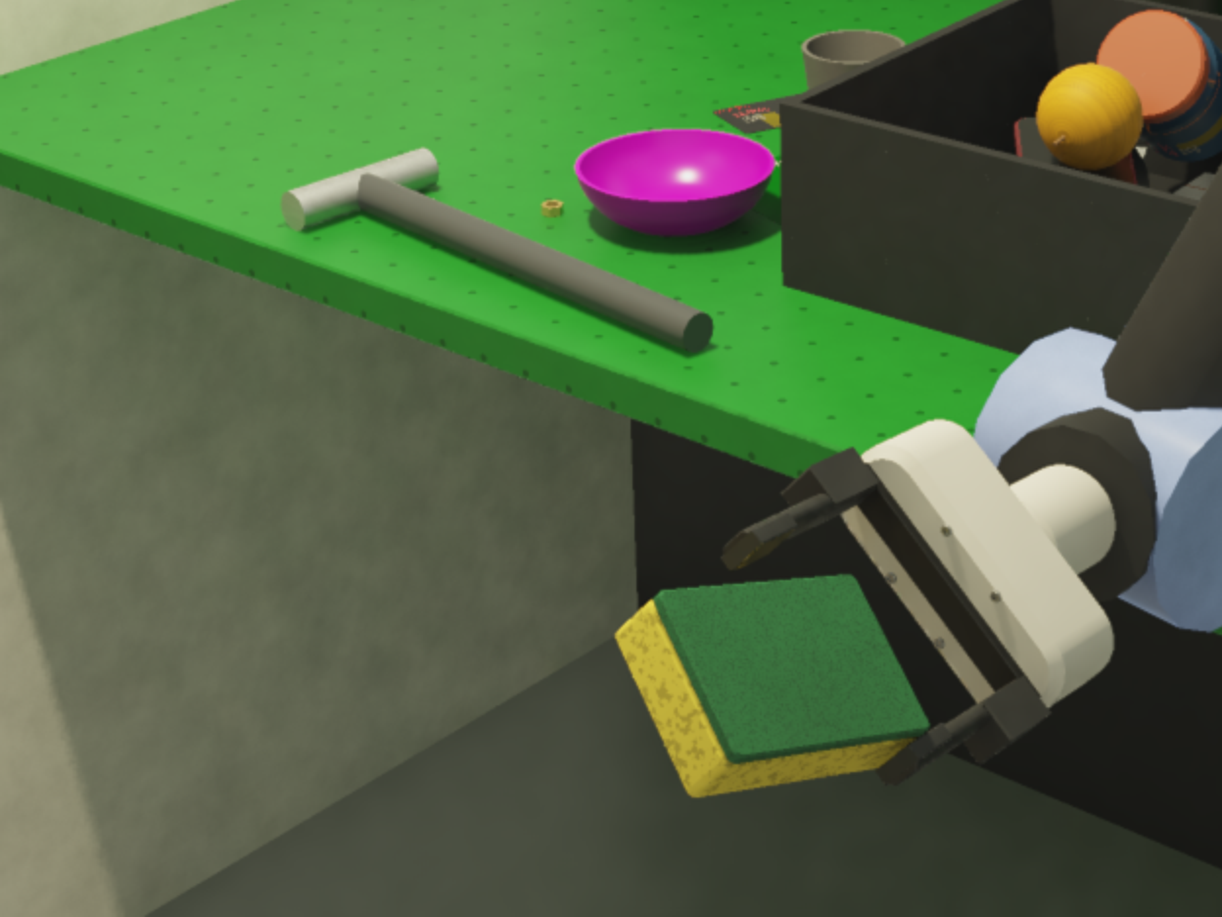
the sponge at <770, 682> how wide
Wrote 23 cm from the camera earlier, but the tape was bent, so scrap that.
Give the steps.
Depth: about 106.4 cm
Endpoints: (756, 583), (788, 780)
Size in the image = sqrt((788 - 756)^2 + (780 - 583)^2) = 200 px
Focal length: about 2820 px
Physical size = depth * size in the image / focal length = 106.4 * 200 / 2820 = 7.5 cm
